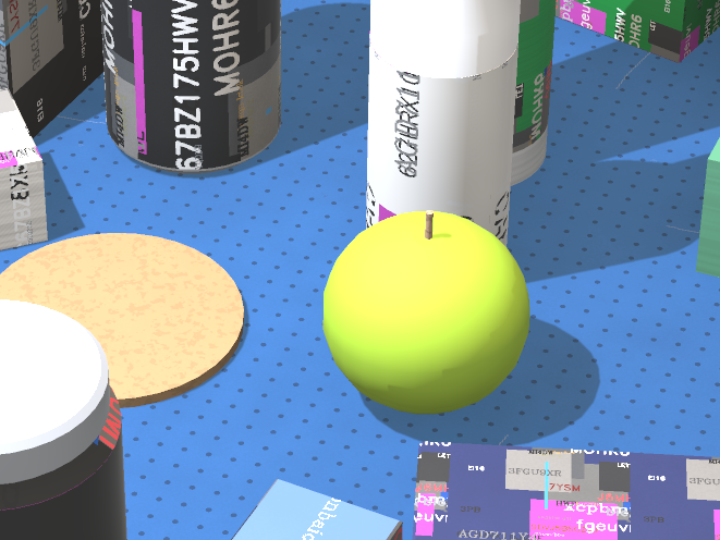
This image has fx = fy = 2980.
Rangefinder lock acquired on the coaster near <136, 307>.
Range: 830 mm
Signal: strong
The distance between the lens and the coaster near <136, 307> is 830 mm.
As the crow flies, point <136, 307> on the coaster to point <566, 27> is 195 mm.
